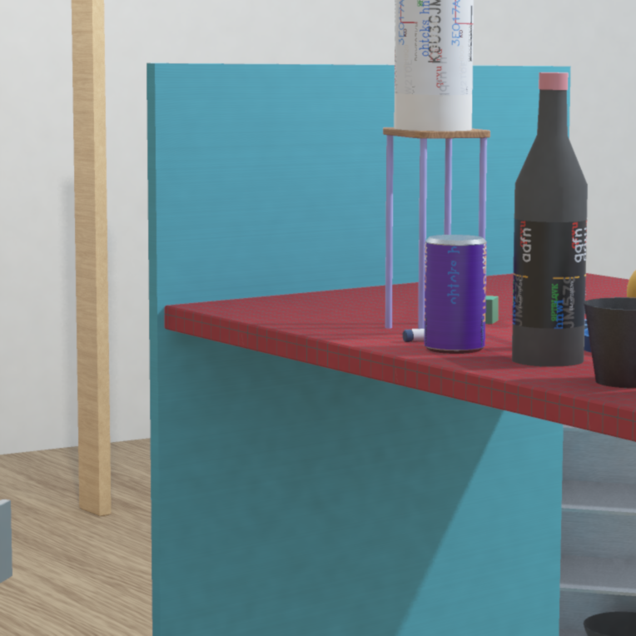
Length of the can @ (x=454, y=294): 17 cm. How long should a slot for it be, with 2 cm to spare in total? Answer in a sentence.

It works out to 19 cm.

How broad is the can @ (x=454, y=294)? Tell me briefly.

9 cm wide.

